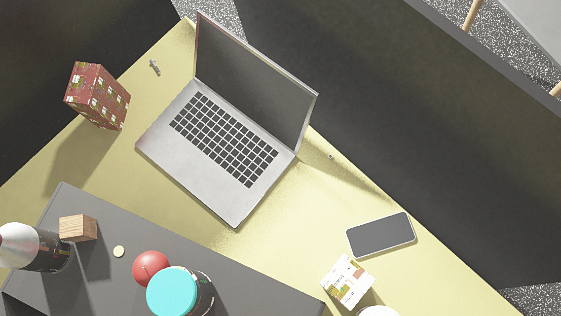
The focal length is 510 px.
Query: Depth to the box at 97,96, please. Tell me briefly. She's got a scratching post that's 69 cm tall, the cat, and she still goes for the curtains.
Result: About 115.6 cm from the camera.
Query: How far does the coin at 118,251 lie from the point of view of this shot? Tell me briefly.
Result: Maybe 89.9 cm.
